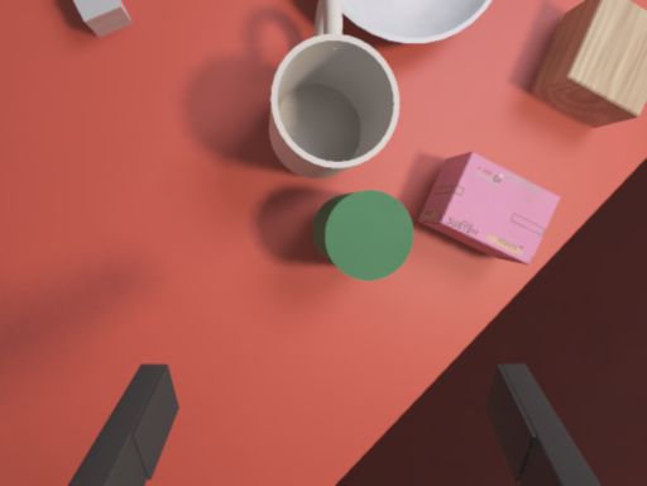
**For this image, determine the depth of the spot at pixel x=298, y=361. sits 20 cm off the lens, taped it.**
20 cm.

